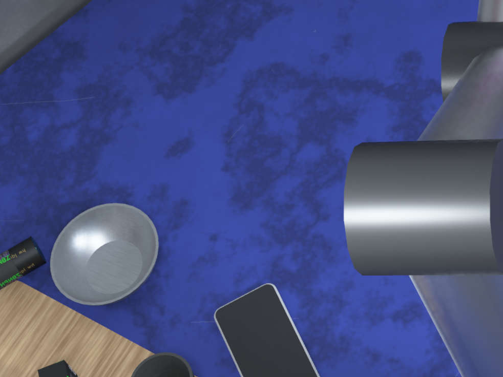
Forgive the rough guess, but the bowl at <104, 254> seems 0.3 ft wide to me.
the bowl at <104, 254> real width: 0.4 ft
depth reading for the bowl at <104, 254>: 7 ft
